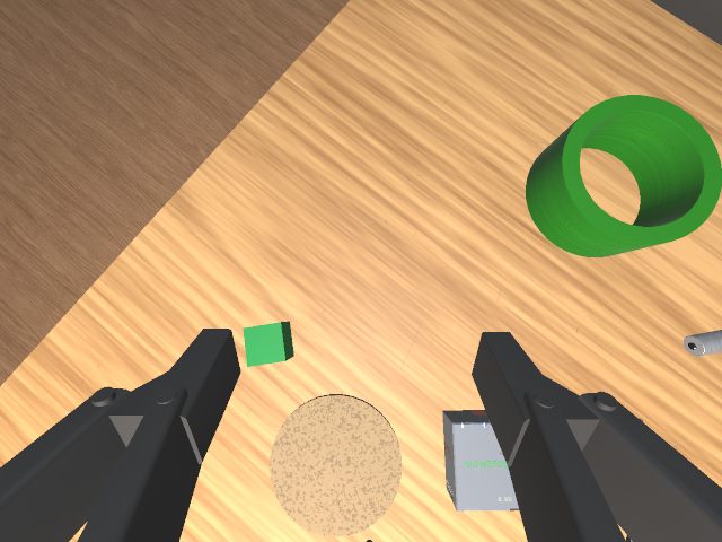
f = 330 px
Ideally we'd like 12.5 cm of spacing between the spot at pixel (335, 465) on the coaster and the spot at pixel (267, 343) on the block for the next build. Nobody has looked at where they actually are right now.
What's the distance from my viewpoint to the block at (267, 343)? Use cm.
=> 21.6 cm
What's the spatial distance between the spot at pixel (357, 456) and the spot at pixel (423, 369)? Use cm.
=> 7.5 cm
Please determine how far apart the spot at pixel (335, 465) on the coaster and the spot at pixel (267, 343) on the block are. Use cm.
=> 9.7 cm
